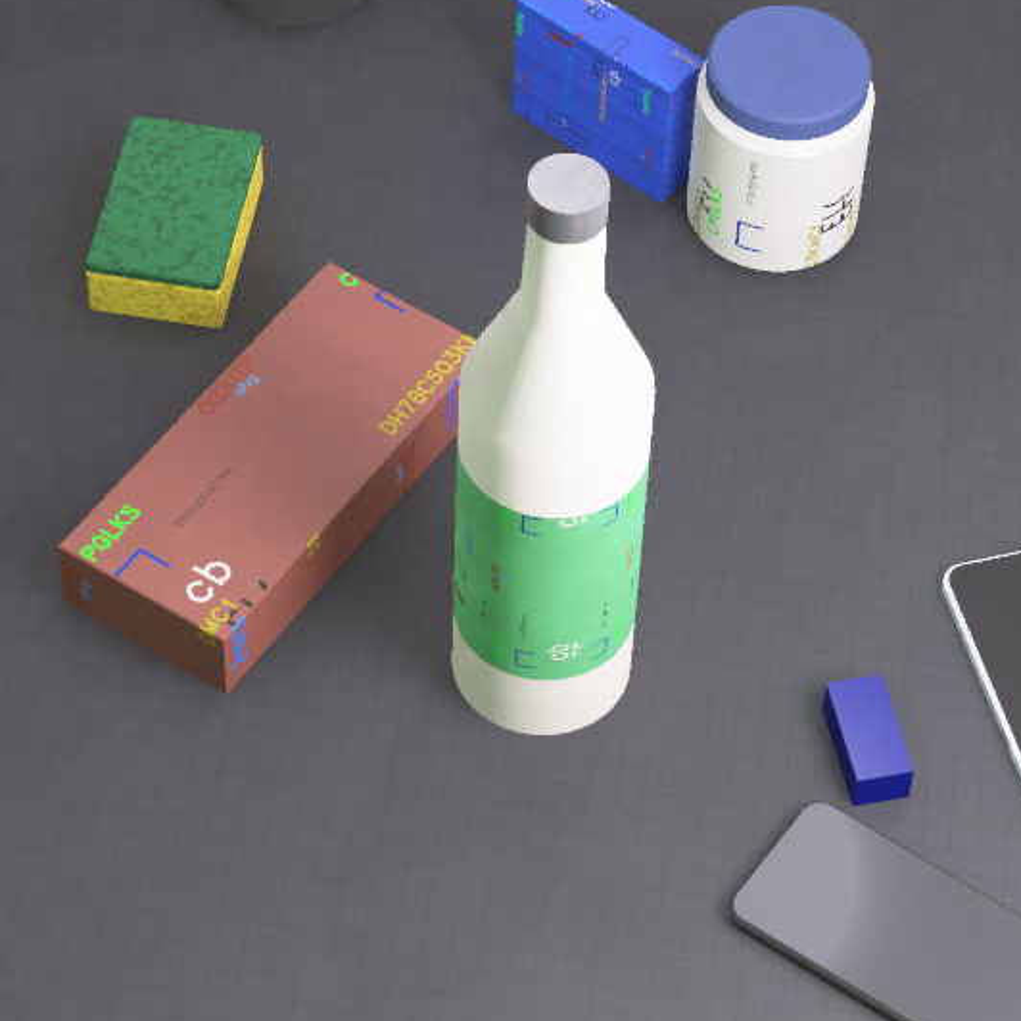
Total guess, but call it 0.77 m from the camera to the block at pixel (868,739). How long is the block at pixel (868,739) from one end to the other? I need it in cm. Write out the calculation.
Depth ≈ 160.3 cm
Edges: (849, 680), (886, 799)
Apparent span = √((886 - 849)² + (799 - 680)²) = 125 px
Focal length ≈ 3830 px
Physical span = depth × apparent span / focal length = 160.3 × 125 / 3830 = 5.2 cm
